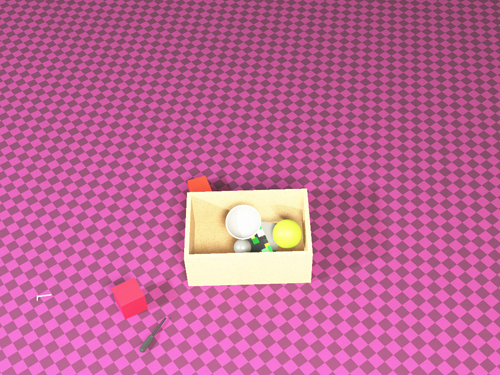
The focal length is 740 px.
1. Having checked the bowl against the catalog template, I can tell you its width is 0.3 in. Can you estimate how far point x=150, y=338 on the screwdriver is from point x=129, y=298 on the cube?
roughly 0.3 ft
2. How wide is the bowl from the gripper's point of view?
I think there's been a mix-up: it looks like 0.3 ft, not 0.3 in.
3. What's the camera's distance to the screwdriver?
roughly 5.6 ft
